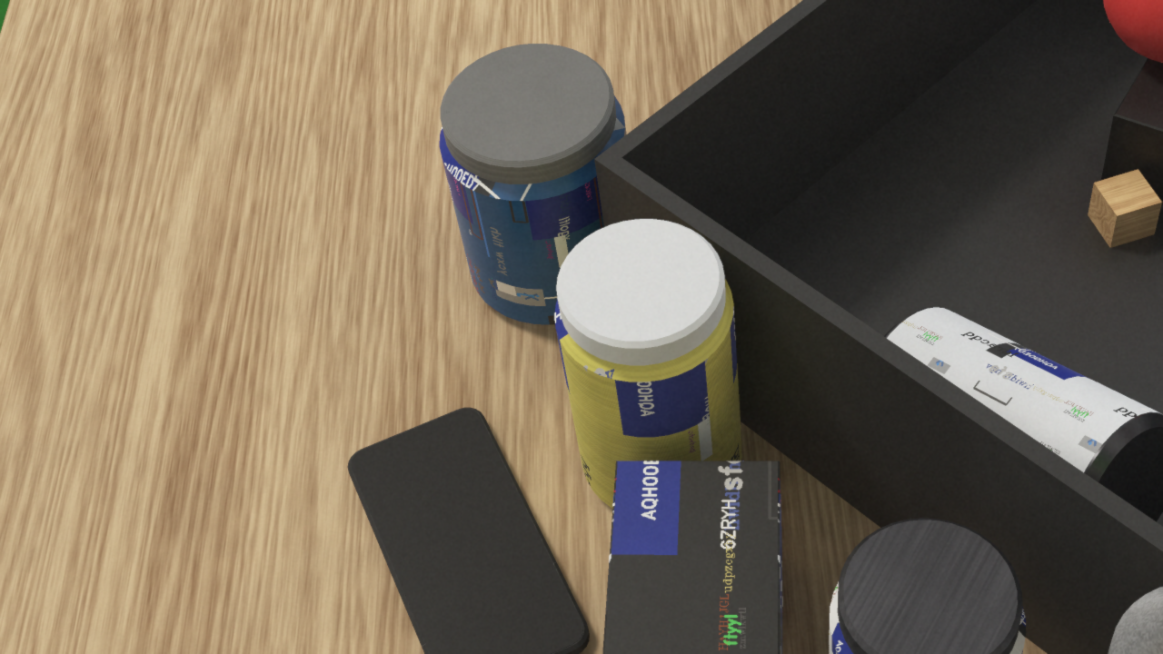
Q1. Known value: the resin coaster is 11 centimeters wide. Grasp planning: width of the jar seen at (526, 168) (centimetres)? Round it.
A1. 7

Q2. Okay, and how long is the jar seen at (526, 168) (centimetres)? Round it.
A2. 13

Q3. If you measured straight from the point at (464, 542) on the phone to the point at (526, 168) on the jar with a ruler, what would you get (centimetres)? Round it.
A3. 17

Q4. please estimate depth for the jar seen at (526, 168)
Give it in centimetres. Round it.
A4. 75

